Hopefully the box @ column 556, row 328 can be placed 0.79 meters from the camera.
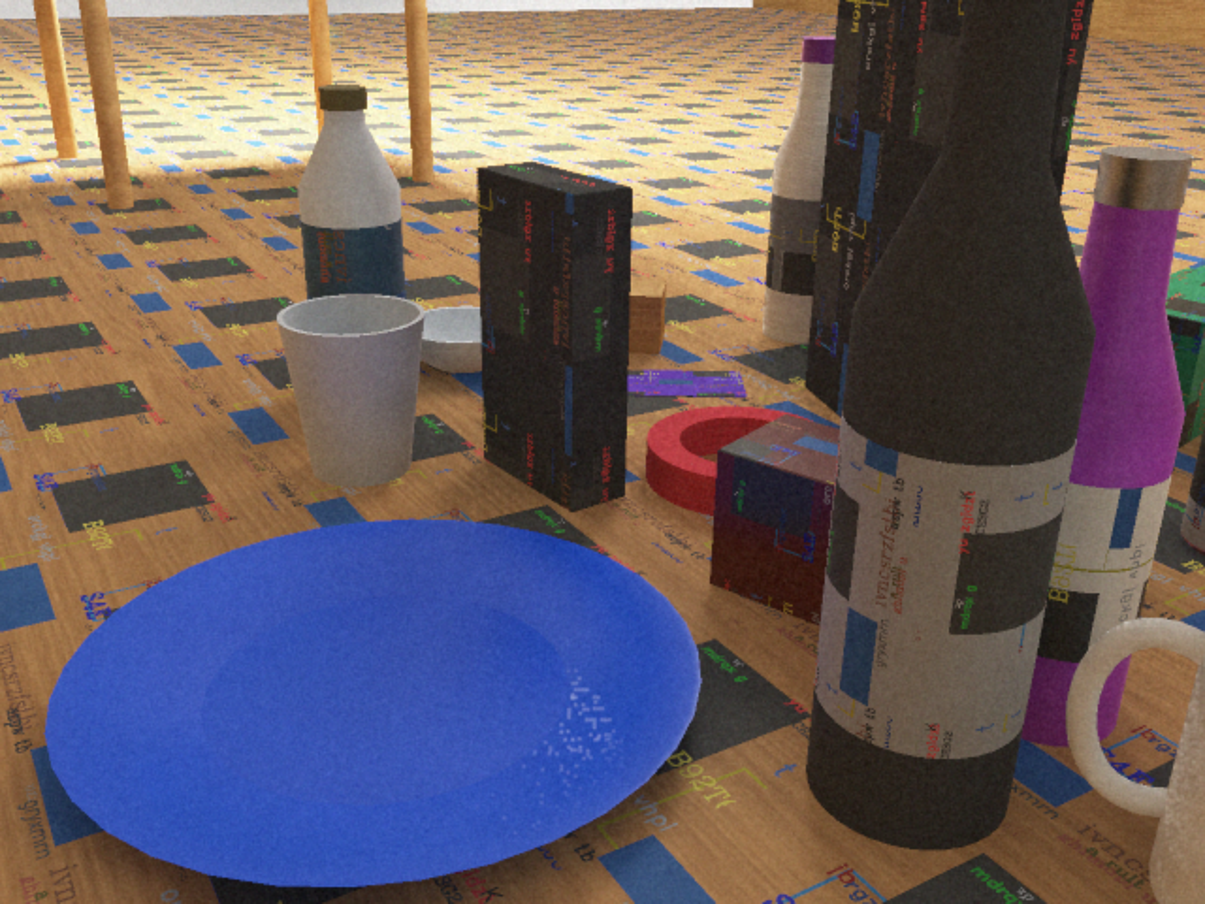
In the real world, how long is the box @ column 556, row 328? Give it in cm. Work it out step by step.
Distance ≈ 66.6 cm
Opposite edges: (554, 168), (554, 501)
Apparent size = 501 − 168 = 333 px
Focal length ≈ 1200 px
True size = distance × apparent size / focal length = 66.6 × 333 / 1200 = 18.5 cm
